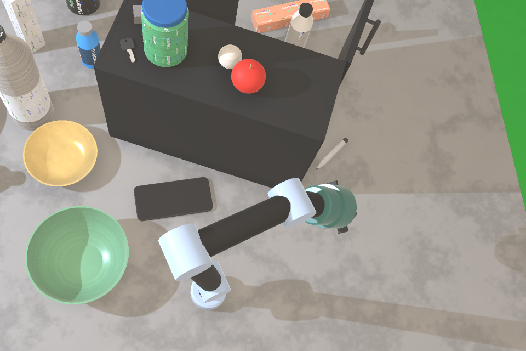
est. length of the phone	0.159 m
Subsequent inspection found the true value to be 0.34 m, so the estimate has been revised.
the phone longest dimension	0.34 m
